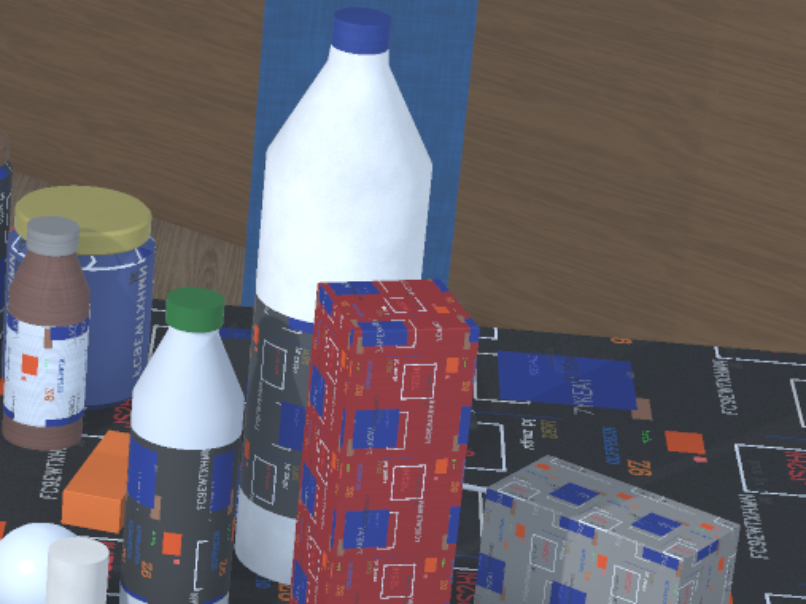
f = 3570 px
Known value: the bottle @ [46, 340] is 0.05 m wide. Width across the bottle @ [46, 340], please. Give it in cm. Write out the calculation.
True size = 5.0 cm (from the question)
So the width is 5.0 cm.
